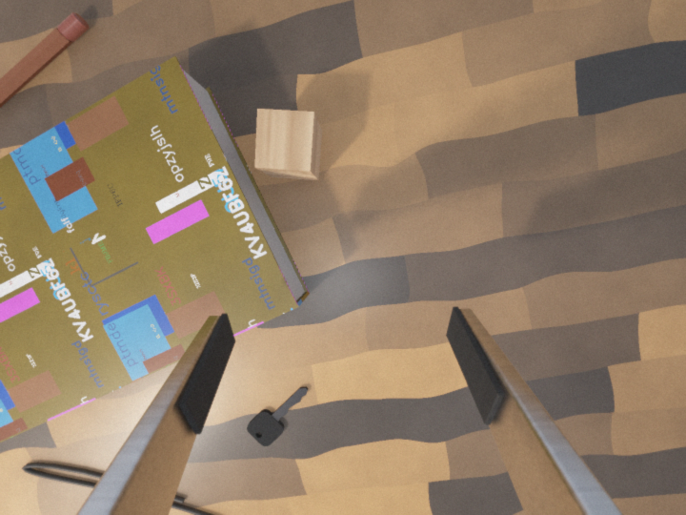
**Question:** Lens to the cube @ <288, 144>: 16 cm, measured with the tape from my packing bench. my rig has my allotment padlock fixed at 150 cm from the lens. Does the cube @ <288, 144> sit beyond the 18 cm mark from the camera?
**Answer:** no

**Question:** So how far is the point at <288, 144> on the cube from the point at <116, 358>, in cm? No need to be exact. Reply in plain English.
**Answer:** It comes to 17 cm.

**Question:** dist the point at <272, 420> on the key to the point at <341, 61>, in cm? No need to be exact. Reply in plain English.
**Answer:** I get 25 cm.

